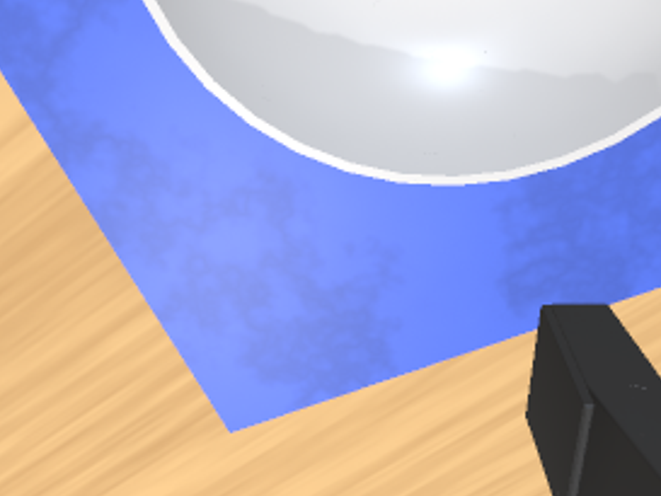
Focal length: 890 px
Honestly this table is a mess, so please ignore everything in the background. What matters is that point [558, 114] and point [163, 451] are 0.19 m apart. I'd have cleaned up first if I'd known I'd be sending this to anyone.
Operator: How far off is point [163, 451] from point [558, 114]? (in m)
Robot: Straight line: 0.19 m.
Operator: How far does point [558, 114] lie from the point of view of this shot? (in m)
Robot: The depth is 0.229 m.
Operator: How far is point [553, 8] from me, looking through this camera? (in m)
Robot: 0.233 m.
